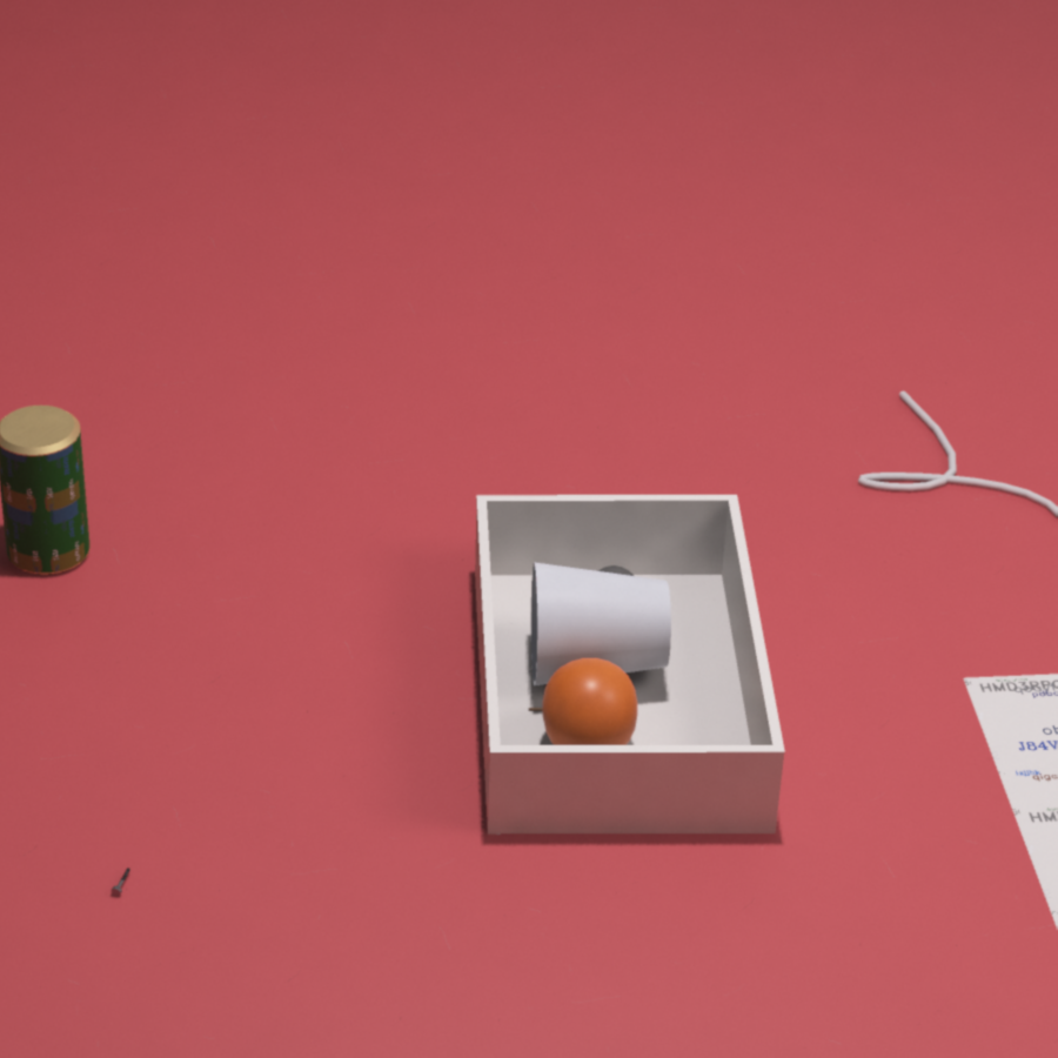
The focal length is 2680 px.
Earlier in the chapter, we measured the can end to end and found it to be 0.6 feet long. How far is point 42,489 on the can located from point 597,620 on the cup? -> 2 feet
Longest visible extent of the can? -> 0.6 feet
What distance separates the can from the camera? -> 9.2 feet
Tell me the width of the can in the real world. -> 0.3 feet
